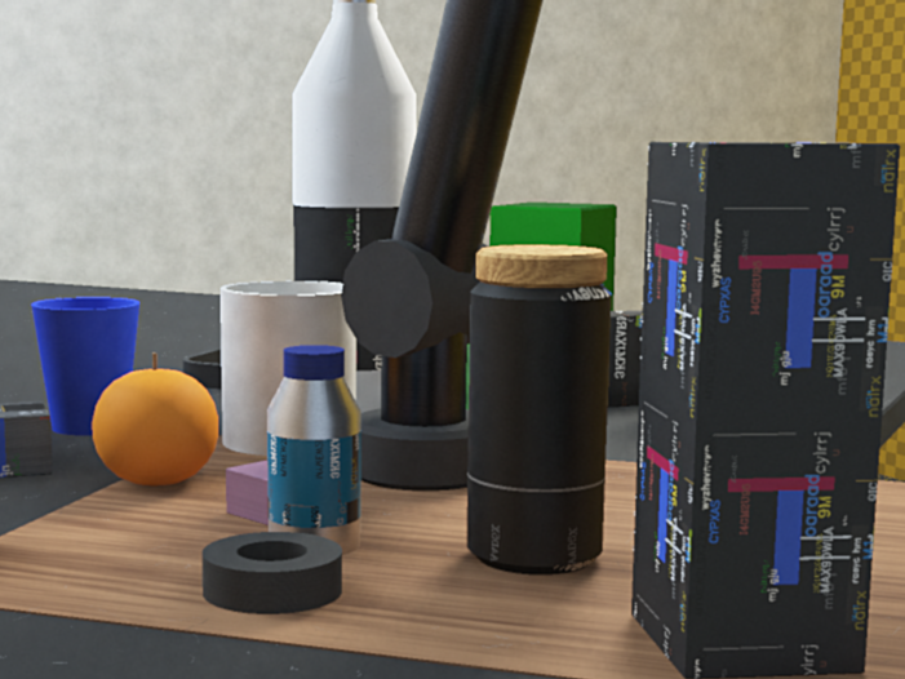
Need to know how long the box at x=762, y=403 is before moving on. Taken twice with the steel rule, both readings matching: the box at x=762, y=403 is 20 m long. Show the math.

20 m can't be right, so I'll go by the picture.
Distance from the camera ≈ 52.4 cm
Edge pixels: (754, 677), (774, 142)
Size in pixels = sqrt((774 - 754)^2 + (677 - 142)^2) = 535 px
Focal length ≈ 1420 px
Actual size = distance from the camera * size in pixels / focal length = 52.4 * 535 / 1420 = 19.7 cm
